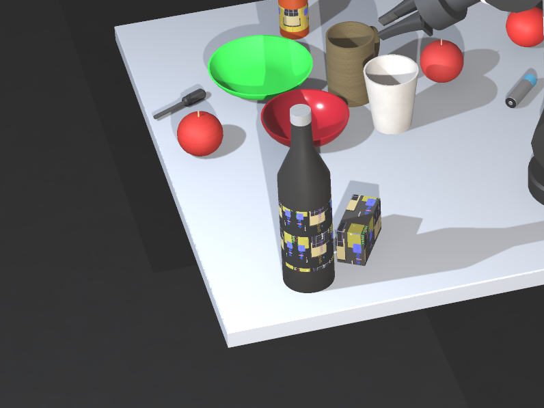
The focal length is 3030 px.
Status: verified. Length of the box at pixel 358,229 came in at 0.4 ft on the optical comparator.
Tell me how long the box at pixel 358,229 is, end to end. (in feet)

0.4 ft.

